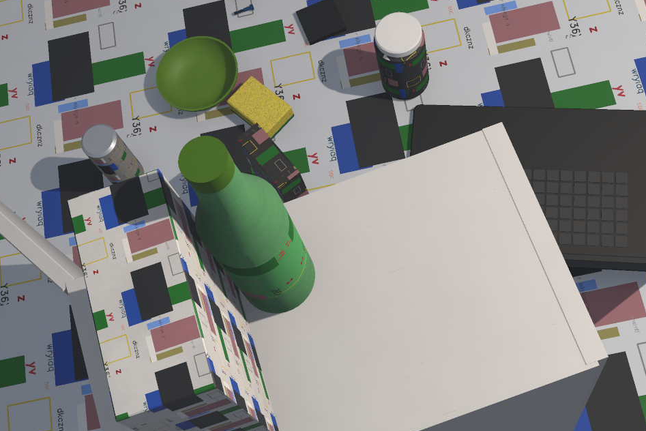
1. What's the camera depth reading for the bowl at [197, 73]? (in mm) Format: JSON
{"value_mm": 1631}
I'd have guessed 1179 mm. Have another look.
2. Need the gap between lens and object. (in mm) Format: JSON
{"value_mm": 1631}
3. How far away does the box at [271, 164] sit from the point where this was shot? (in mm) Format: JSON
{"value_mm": 1362}
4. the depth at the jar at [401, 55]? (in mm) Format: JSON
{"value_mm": 1440}
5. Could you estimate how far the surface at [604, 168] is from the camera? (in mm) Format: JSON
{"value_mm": 1467}
